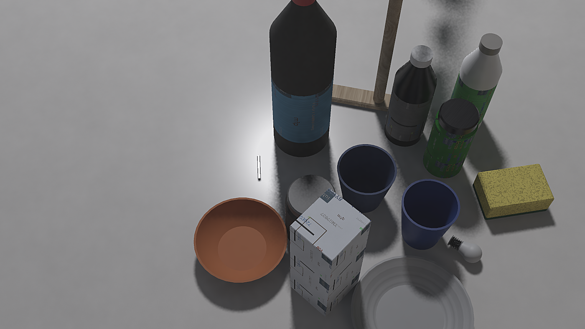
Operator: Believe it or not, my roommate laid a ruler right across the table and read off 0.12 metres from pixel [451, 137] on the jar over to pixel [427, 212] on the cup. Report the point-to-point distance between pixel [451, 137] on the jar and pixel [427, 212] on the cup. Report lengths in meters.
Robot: 0.12 metres
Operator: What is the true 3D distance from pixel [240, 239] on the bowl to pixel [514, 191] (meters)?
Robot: Roughly 0.41 metres
